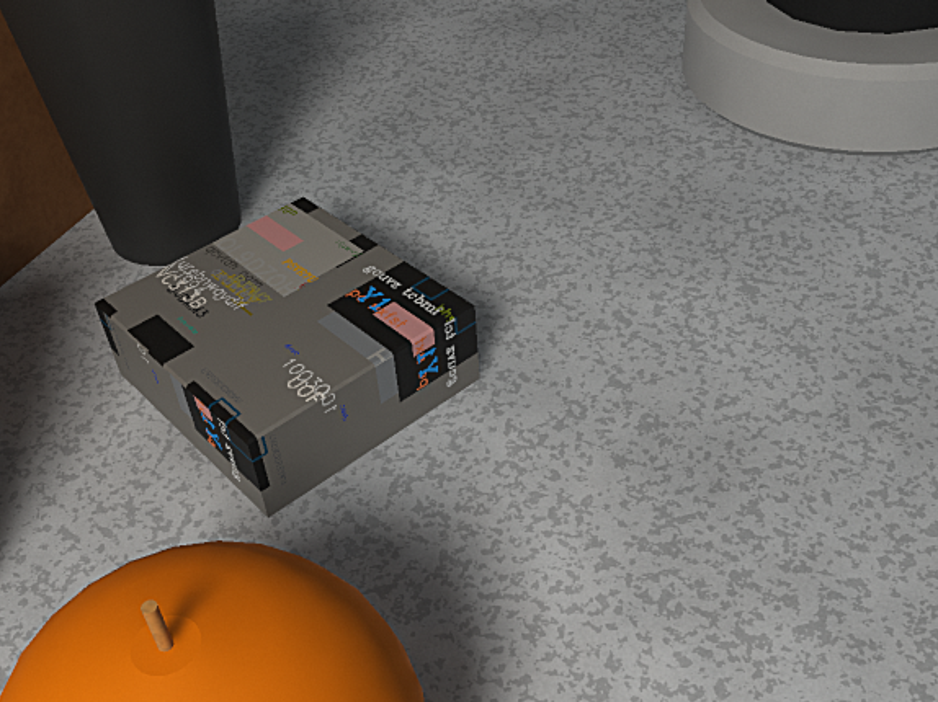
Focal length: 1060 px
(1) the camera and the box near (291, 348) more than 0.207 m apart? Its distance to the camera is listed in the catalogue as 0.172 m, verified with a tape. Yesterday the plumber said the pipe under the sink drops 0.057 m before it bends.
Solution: No.
